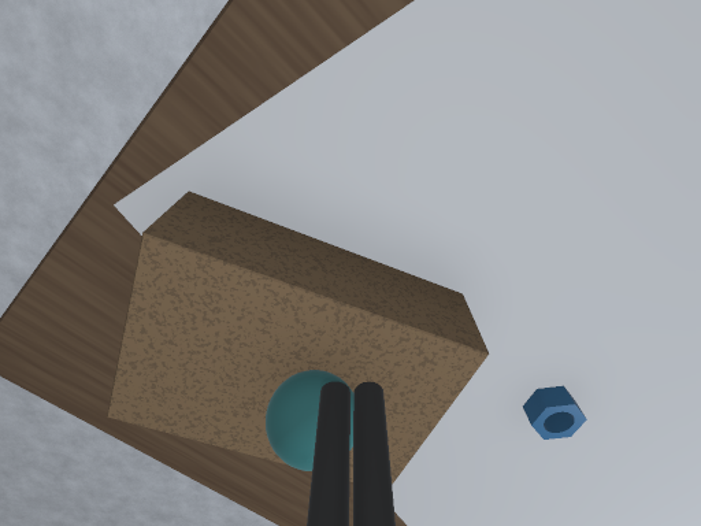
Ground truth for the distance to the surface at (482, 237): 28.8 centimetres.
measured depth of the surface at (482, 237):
28.8 centimetres
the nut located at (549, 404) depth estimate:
33.8 centimetres
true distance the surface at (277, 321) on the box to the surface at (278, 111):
12.6 centimetres
